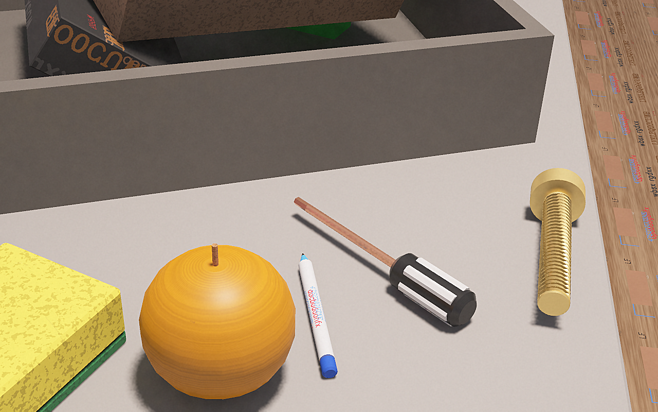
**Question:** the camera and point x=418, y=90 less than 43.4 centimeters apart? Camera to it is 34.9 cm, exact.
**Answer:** Yes

